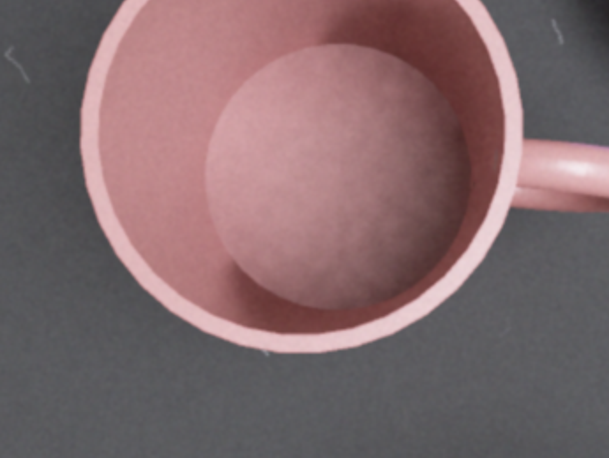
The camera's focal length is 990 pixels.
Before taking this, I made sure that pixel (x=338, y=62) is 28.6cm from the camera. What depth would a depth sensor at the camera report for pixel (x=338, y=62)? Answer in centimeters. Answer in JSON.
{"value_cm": 28.6}

